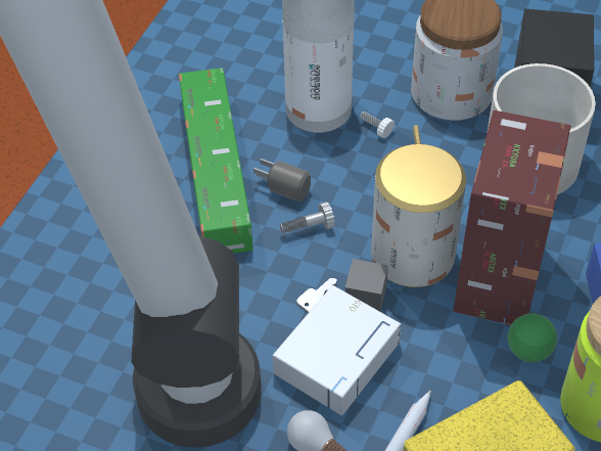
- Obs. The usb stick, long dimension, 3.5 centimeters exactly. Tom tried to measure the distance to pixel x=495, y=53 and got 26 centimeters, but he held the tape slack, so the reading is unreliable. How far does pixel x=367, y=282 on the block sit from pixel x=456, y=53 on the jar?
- Just about 23.9 centimeters.
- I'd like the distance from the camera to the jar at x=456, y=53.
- It's about 107.5 centimeters away.
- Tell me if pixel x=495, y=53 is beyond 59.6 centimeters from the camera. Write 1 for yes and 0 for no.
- 1
